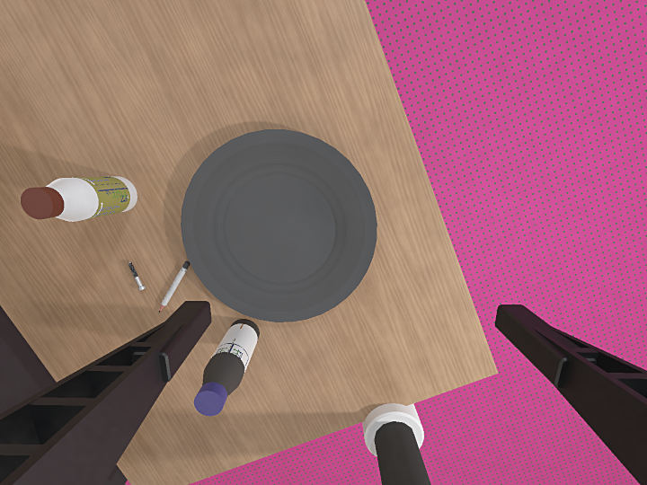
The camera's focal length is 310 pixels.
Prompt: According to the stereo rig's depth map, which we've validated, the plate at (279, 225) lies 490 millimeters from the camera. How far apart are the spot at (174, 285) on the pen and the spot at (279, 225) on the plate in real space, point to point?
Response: 202 millimeters

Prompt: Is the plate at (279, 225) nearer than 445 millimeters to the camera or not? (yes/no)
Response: no

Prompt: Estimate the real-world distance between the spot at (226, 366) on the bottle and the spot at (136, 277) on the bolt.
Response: 233 millimeters

